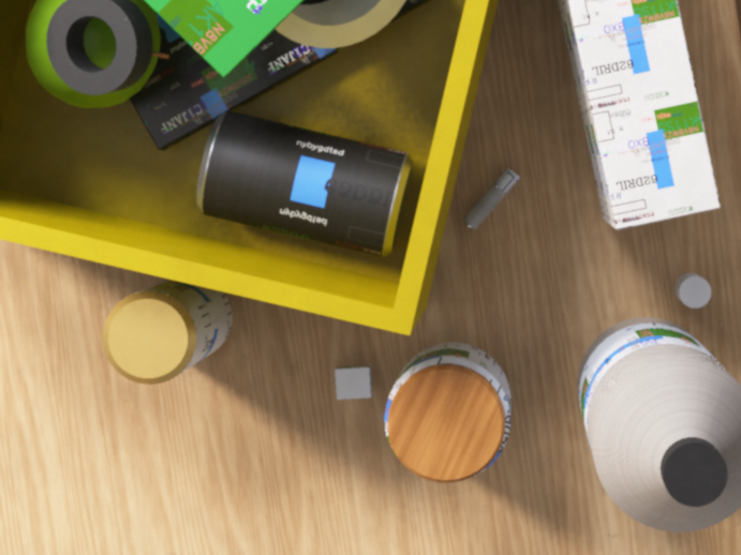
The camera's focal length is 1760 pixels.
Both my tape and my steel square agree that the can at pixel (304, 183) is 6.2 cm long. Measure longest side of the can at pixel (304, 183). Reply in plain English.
It's 6.2 cm long.
